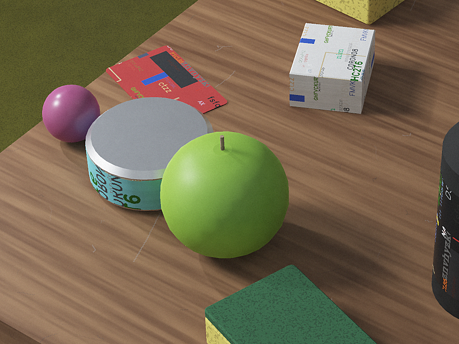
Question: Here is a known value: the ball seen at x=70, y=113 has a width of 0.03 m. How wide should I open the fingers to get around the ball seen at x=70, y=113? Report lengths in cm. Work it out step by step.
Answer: Actual size = 3.0 cm (given)
No estimate is needed, so the answer is 3.0 cm.
